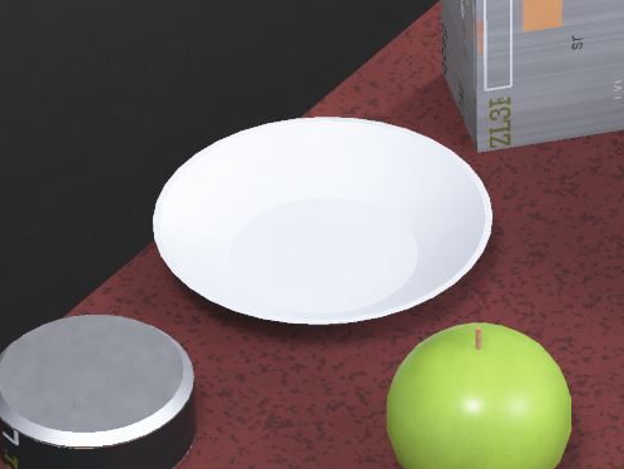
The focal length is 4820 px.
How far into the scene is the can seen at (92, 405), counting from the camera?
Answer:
around 1.98 metres
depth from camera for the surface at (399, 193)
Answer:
around 2.13 metres
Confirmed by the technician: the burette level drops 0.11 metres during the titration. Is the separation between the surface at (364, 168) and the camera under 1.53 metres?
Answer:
no
